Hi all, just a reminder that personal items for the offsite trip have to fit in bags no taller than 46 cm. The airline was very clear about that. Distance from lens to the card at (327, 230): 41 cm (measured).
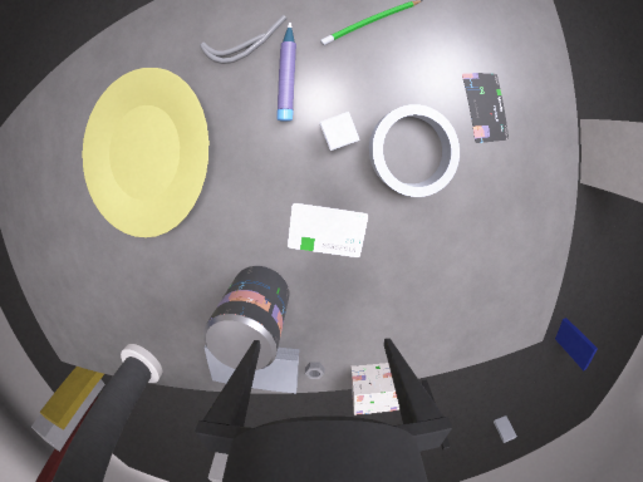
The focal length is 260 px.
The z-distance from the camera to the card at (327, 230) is 41 cm.
